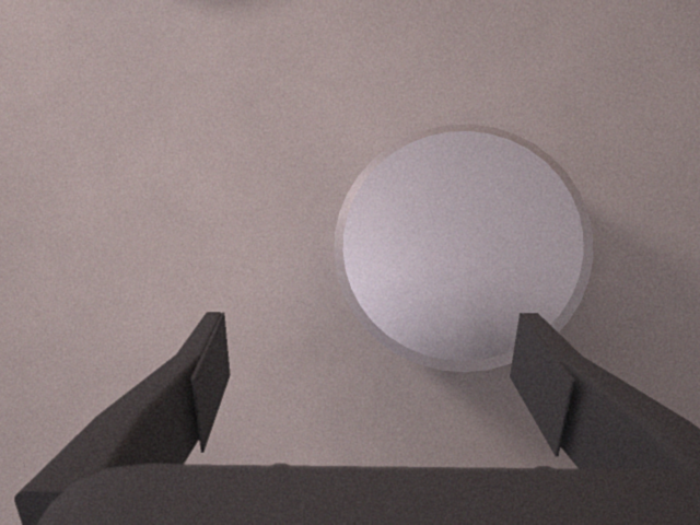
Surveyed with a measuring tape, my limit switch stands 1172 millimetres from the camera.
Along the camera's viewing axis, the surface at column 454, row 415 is 191 millimetres out.
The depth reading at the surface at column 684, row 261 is 185 millimetres.
